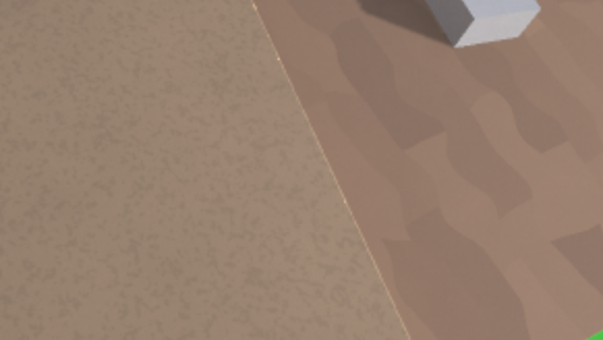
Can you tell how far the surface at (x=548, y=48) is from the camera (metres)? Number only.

0.257

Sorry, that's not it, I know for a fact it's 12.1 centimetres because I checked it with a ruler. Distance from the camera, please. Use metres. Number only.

0.121

